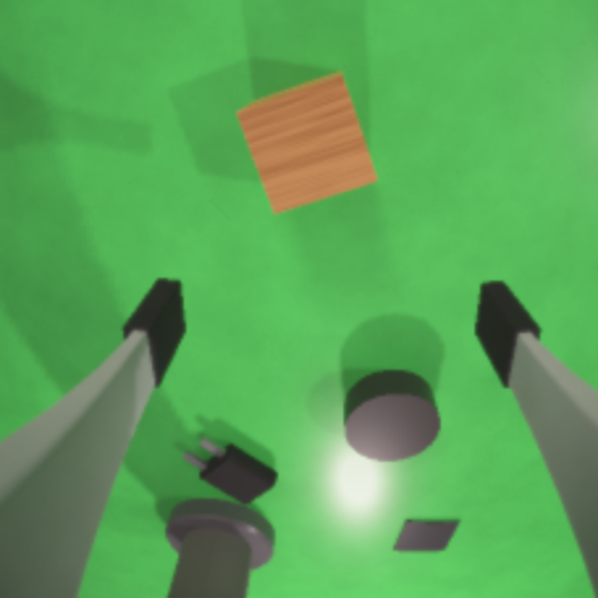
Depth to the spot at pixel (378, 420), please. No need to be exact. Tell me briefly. The spot at pixel (378, 420) has a depth from the camera of 30 cm.
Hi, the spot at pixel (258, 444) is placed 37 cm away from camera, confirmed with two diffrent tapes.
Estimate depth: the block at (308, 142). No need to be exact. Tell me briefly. The camera is separated from the block at (308, 142) by 21 cm.
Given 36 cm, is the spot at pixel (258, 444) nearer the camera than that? No
